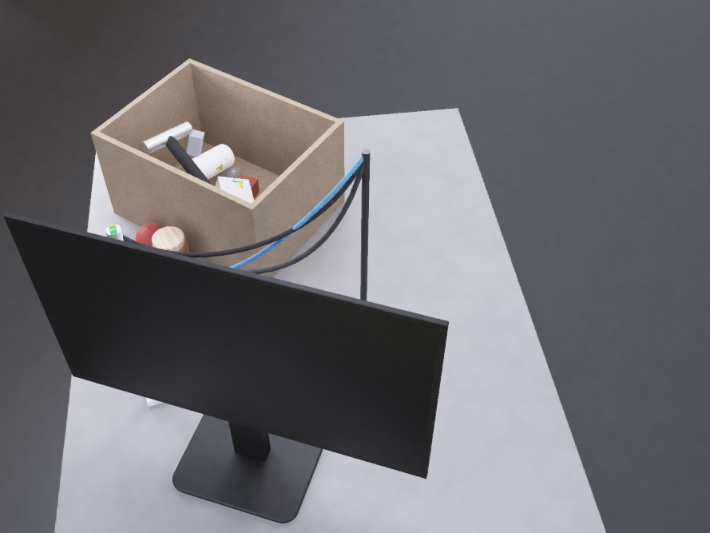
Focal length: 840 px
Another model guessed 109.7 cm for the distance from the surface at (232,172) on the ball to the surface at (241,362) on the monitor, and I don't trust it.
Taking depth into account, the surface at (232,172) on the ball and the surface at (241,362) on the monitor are 75.5 cm apart.
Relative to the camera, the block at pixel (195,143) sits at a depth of 174.8 cm.
